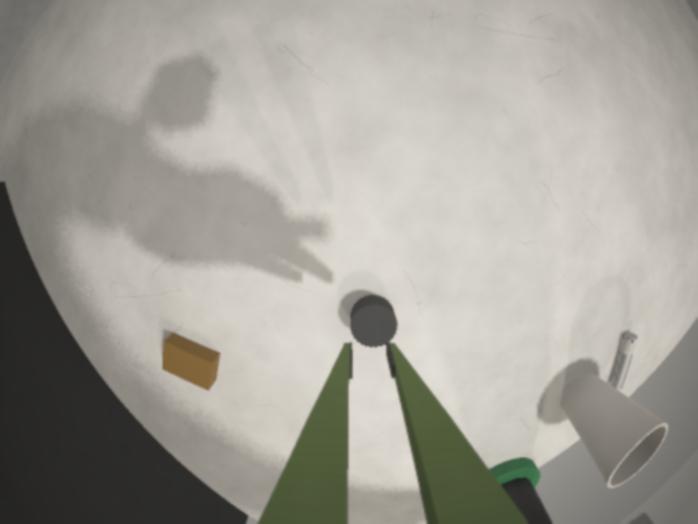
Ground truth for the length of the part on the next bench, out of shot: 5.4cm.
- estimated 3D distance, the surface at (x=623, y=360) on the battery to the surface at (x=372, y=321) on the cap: 29cm
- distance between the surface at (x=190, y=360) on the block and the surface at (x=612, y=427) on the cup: 36cm
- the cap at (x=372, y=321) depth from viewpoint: 20cm
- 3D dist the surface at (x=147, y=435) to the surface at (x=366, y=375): 49cm
